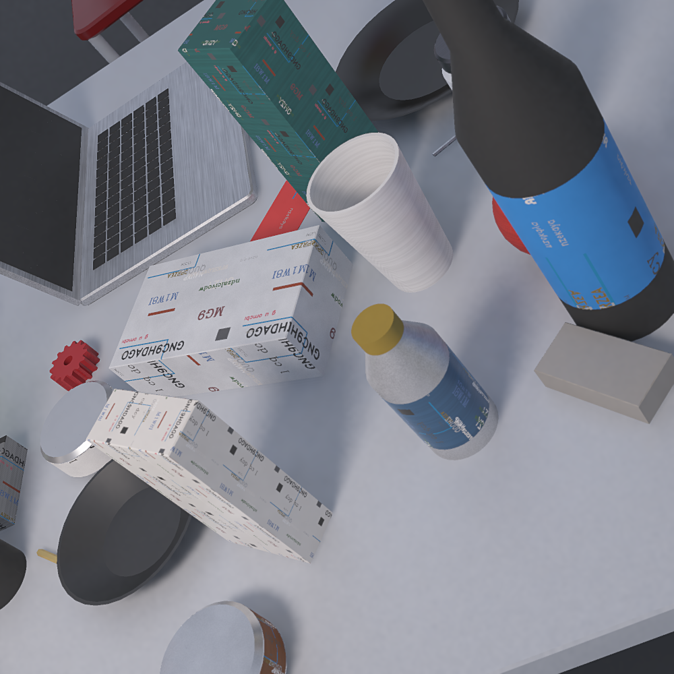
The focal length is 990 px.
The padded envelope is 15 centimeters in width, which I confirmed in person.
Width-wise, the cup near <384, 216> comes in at 6.8 centimeters.
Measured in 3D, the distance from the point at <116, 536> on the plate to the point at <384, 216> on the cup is 34.1 centimeters.
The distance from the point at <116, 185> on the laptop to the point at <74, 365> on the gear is 27.1 centimeters.
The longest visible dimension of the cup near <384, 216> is 12.7 centimeters.
